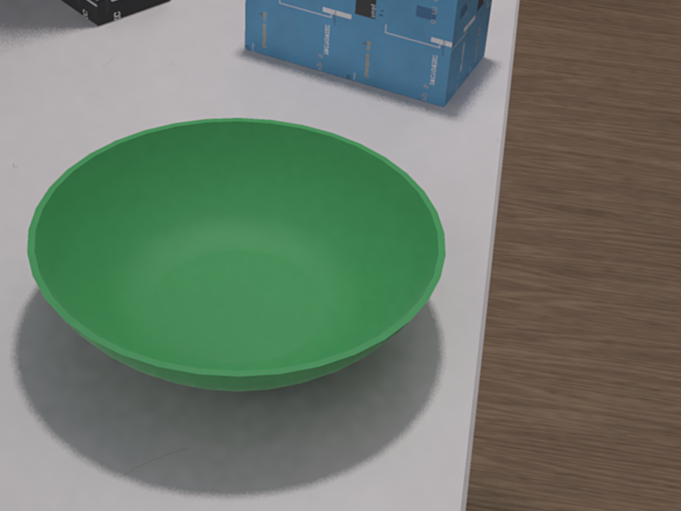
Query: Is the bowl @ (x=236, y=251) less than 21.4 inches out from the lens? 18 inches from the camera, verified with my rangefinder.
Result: Yes.
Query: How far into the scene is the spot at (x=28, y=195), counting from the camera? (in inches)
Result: 18.9 inches.
